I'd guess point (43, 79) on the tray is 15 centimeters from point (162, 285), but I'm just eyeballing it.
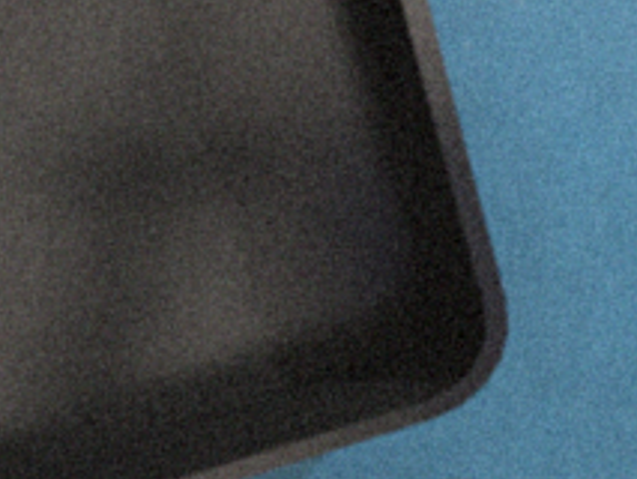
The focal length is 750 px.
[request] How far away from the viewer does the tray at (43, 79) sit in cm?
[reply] About 23 cm.
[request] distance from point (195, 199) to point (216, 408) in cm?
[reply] About 7.7 cm.
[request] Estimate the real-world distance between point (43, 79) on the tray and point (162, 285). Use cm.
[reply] About 8.1 cm.
